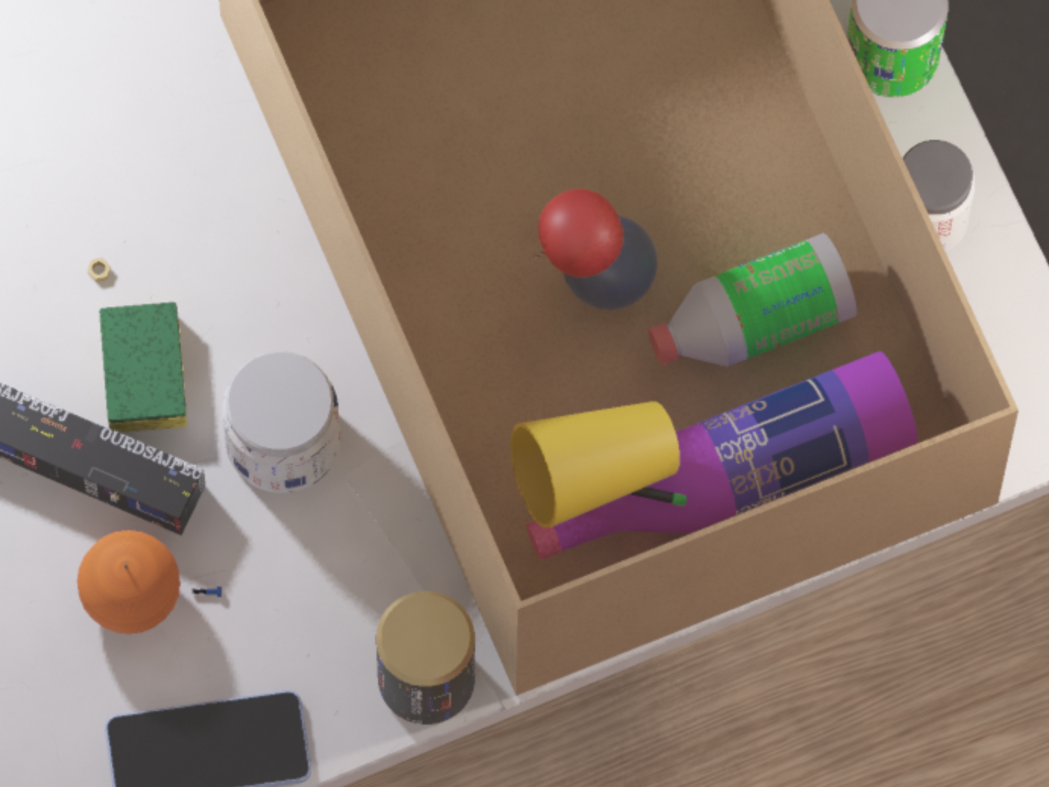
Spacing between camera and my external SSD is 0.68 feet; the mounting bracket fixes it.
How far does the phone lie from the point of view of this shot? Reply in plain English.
Around 17.8 feet.

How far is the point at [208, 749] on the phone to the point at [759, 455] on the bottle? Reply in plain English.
I get 1.5 feet.

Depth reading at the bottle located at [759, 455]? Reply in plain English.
About 17.9 feet from the camera.

